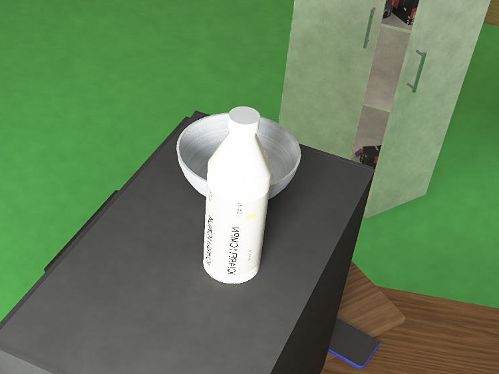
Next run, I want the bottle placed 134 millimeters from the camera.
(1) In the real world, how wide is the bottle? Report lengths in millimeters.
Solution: 63 millimeters
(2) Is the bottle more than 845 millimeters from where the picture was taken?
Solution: no
